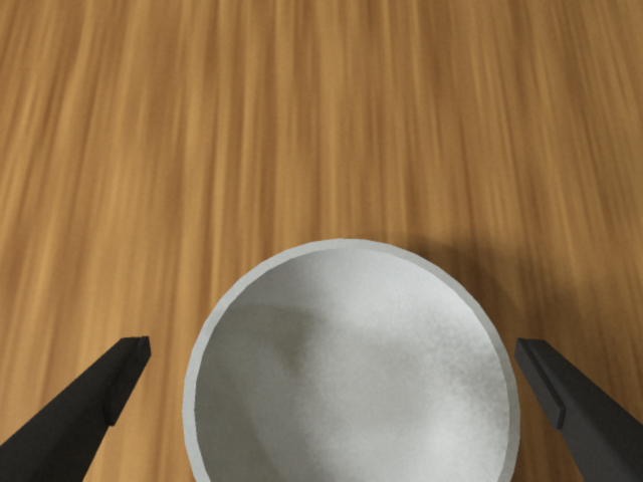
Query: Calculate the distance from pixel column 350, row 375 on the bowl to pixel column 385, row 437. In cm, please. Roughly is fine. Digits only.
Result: 2
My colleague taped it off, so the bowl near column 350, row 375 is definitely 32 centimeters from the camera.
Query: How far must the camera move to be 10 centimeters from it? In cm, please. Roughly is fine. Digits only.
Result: 22
